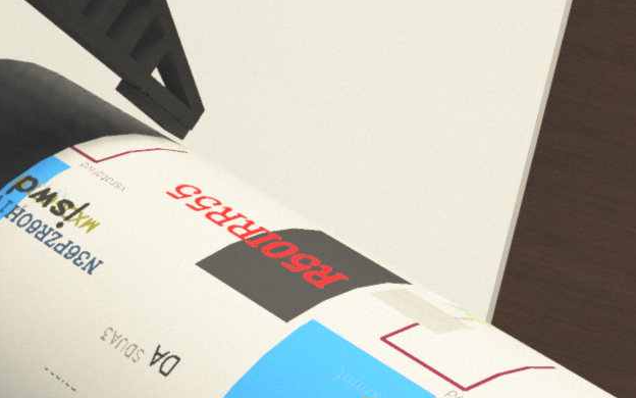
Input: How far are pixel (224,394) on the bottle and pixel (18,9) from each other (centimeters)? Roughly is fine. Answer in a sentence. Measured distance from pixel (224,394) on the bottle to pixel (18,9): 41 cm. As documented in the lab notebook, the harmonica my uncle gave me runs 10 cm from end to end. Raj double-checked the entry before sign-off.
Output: The segment joining pixel (224,394) on the bottle and pixel (18,9) has a length of 41 cm.
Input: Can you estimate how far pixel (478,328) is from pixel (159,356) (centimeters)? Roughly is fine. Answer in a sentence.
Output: A straight line from pixel (159,356) to pixel (478,328) would be 5 cm long.
